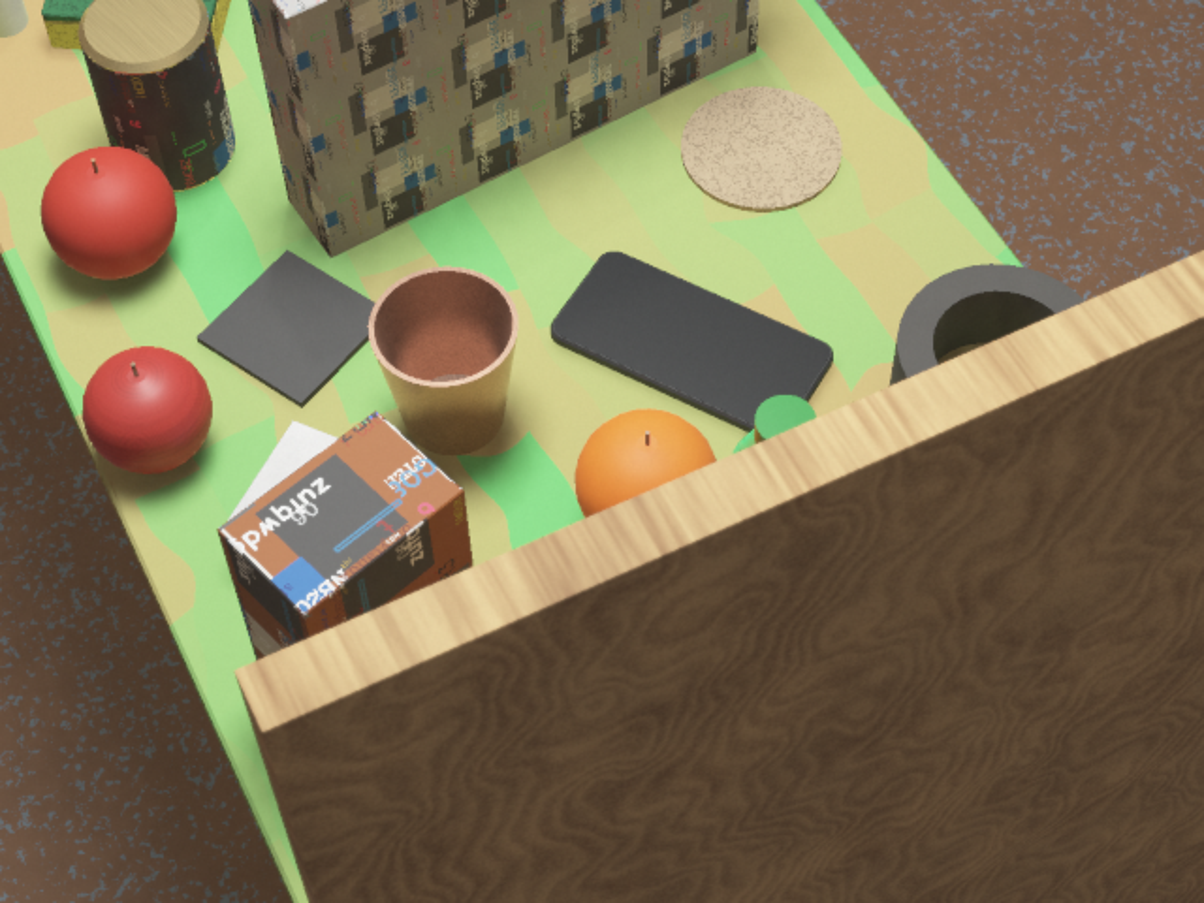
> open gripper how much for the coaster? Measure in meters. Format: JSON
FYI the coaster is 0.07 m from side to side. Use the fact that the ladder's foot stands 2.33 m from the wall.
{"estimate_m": 0.07}
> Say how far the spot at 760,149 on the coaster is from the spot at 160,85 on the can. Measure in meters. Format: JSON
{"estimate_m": 0.26}
